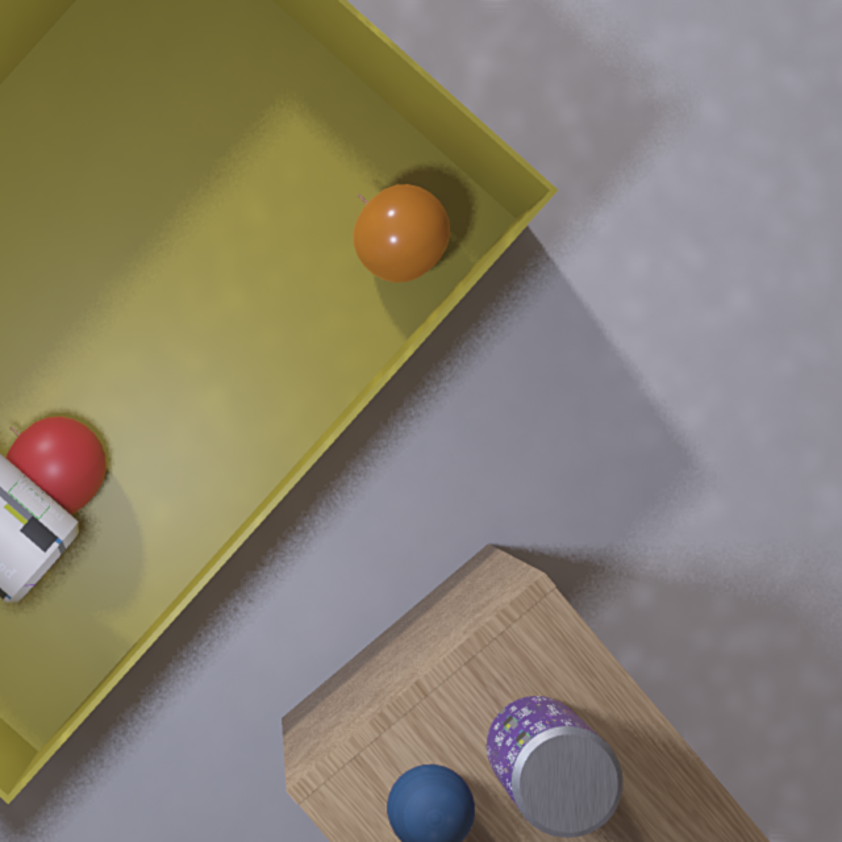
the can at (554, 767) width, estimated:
6.2 centimetres
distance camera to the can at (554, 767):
99.9 centimetres
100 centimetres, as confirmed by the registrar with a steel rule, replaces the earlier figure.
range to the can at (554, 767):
100 centimetres
